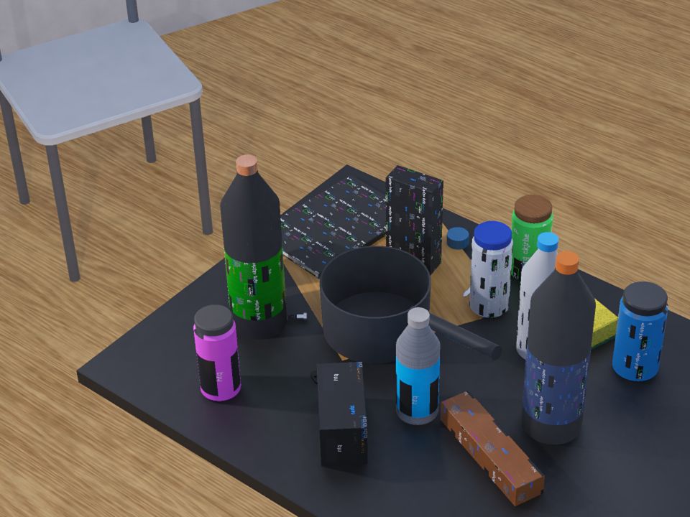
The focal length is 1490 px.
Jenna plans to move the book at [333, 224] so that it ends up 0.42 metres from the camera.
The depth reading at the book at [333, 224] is 2.51 metres.
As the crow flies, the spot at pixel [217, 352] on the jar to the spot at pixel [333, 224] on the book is 0.45 metres.
